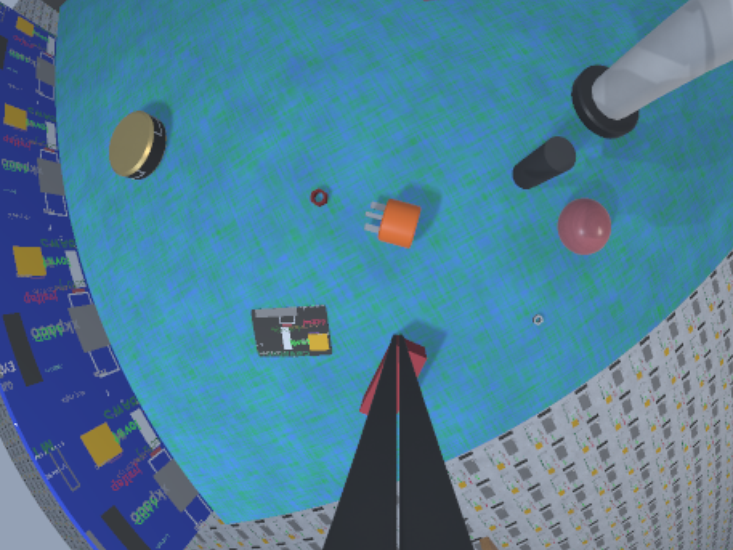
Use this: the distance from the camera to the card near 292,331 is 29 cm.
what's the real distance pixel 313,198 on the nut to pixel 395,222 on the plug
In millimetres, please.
77 millimetres
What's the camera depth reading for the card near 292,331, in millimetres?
290 millimetres
